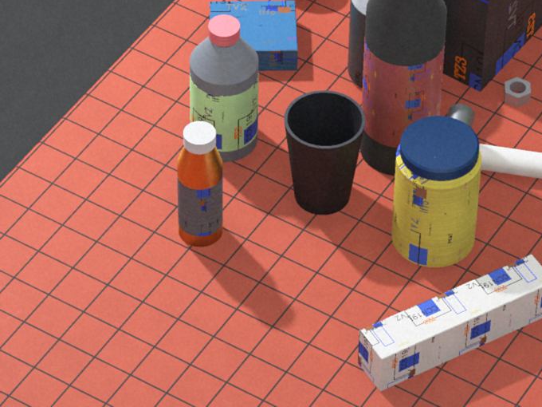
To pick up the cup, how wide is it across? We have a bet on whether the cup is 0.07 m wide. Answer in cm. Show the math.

Distance ≈ 275.9 cm
Endpoints: (289, 157), (360, 147)
Size in pixels = √((360 - 289)² + (157 - 147)²) = 72 px
Focal length ≈ 2930 px
Physical size = distance × size in pixels / focal length = 275.9 × 72 / 2930 = 6.8 cm
